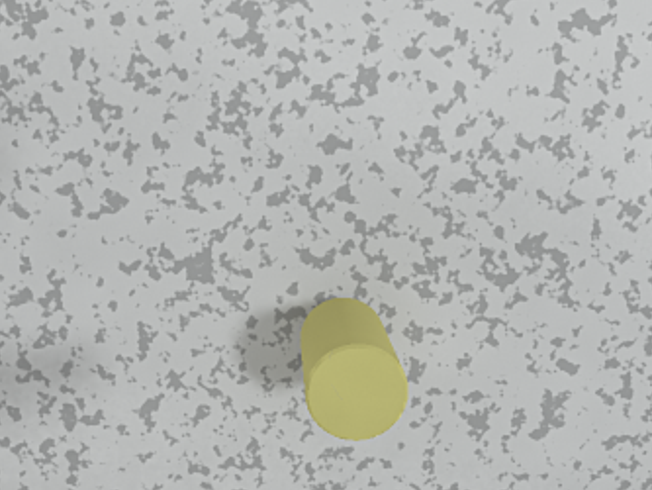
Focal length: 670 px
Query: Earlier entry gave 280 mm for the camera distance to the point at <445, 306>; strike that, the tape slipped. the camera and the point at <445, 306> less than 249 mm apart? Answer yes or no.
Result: Yes
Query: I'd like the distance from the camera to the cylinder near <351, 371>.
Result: In camera coordinates, the cylinder near <351, 371> has a depth of 172 mm.
